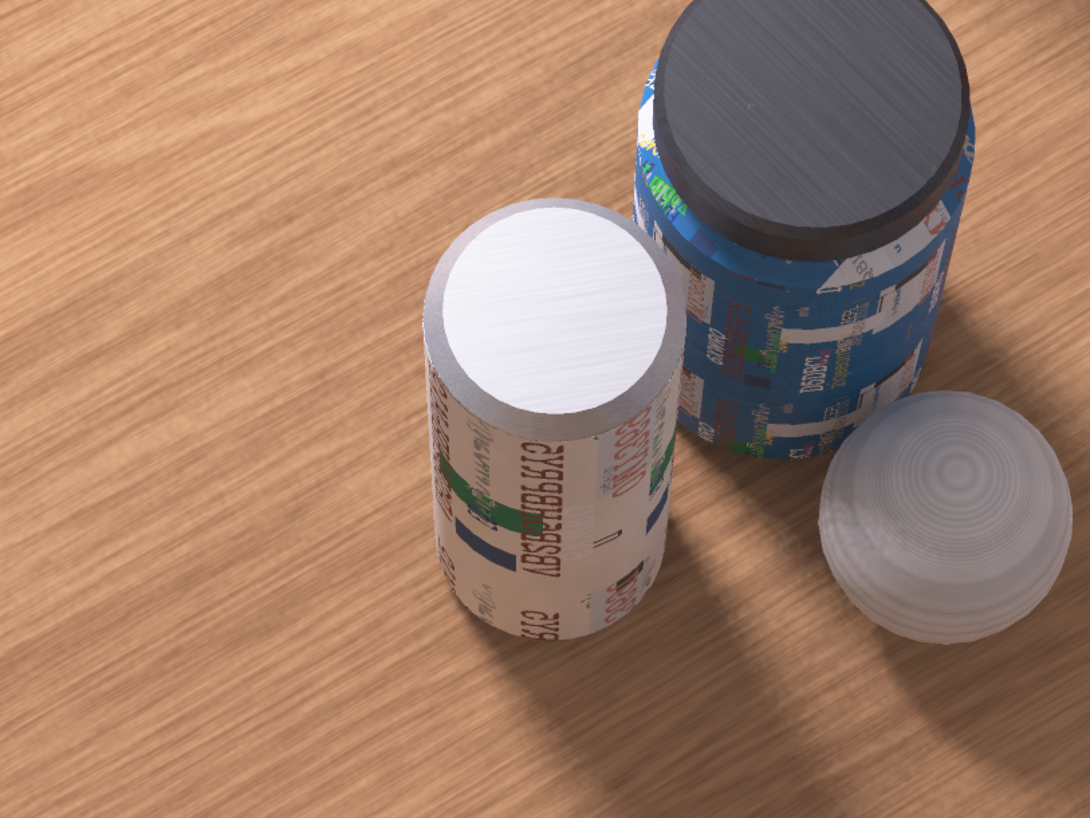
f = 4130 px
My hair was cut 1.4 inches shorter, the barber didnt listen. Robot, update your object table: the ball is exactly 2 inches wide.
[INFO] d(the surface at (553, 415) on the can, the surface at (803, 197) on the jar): 3 inches.
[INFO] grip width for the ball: 2 inches.
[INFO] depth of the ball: 32 inches.
